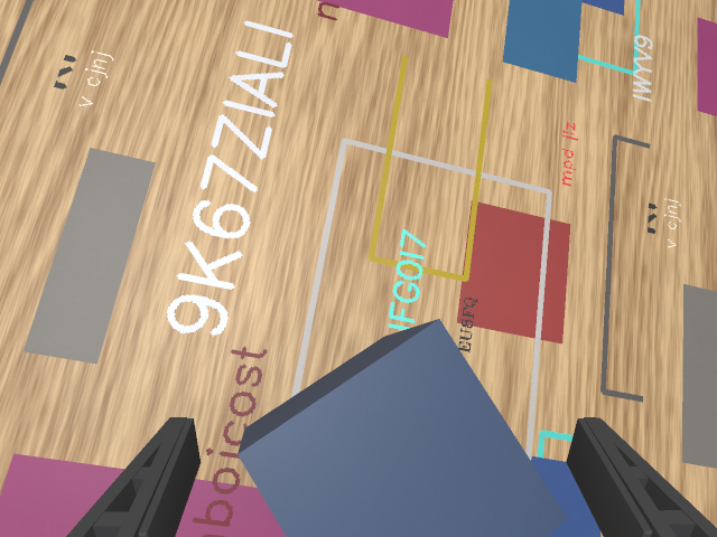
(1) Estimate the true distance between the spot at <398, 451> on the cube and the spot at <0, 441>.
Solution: approximately 9.5 centimeters
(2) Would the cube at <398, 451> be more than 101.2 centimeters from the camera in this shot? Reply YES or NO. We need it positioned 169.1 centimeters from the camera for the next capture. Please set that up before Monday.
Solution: NO
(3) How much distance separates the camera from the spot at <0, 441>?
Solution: approximately 11.6 centimeters
